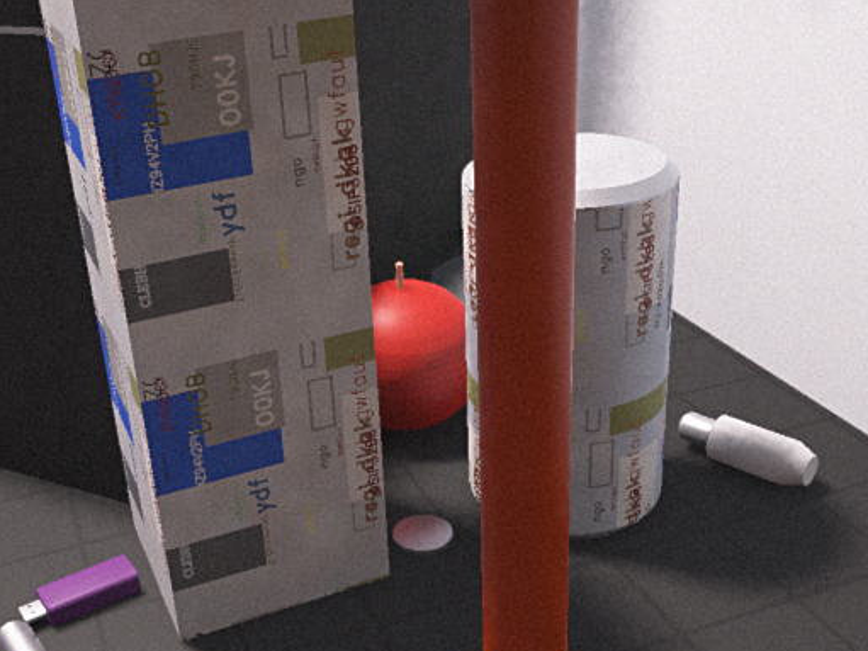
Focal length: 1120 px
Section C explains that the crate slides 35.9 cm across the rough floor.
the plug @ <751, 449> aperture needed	1.6 cm.
